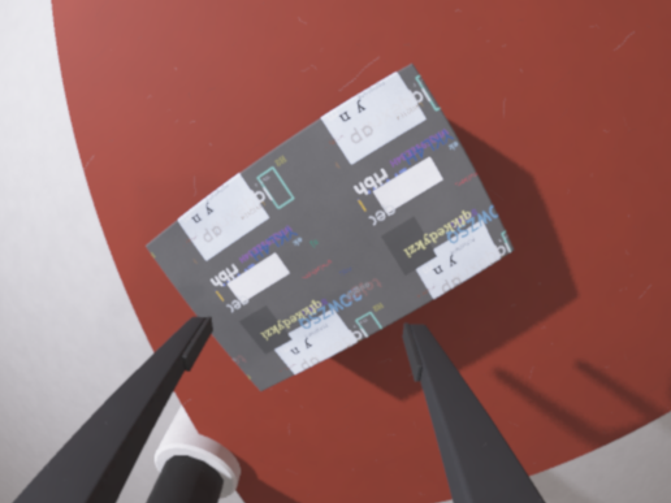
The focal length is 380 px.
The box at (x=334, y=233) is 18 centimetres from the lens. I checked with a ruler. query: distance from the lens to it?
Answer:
18 centimetres
